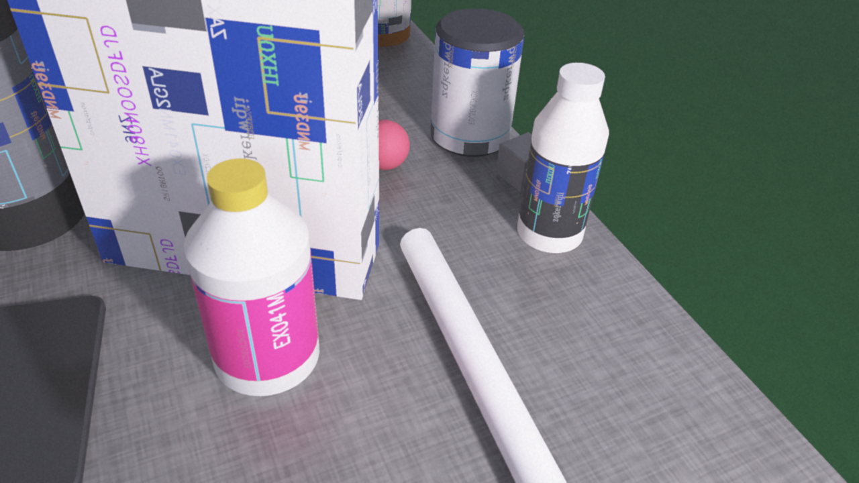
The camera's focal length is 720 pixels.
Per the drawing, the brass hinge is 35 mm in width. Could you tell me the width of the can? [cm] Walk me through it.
Distance ~ 61.2 cm
Endpoints: (433, 79), (517, 85)
Size in pixels = sqrt((517 - 433)**2 + (85 - 79)**2) = 84 px
Real size = distance * size in pixels / focal length = 61.2 * 84 / 720 = 7.1 cm
